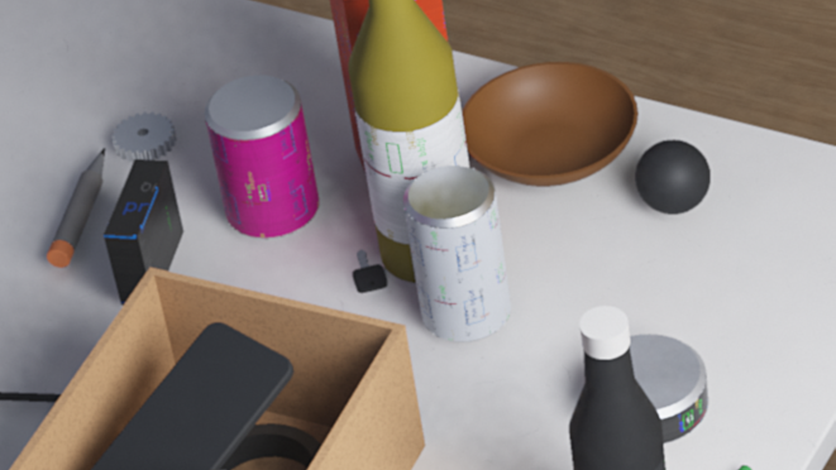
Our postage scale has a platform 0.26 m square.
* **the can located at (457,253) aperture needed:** 0.07 m
